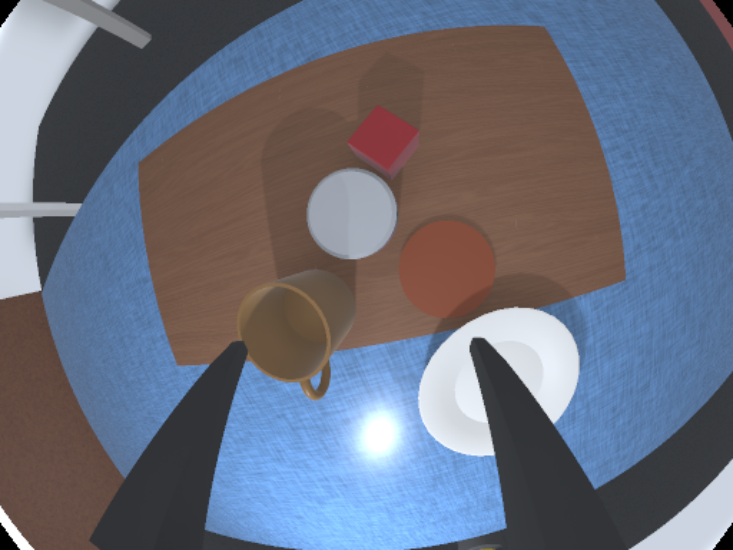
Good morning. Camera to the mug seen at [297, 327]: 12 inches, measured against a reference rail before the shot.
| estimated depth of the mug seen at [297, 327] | 12 inches |
